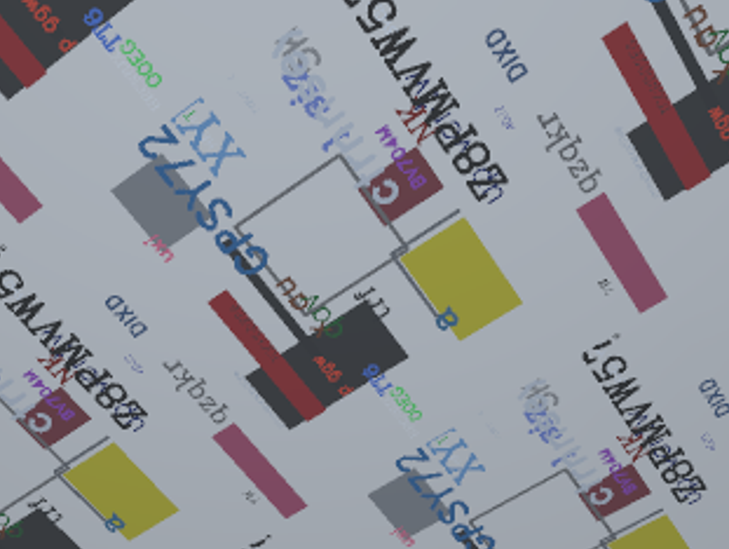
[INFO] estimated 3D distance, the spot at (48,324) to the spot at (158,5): 5 centimeters.
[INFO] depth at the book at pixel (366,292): 13 centimeters.
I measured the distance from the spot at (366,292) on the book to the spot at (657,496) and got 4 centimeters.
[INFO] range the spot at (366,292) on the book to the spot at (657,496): 4 centimeters.
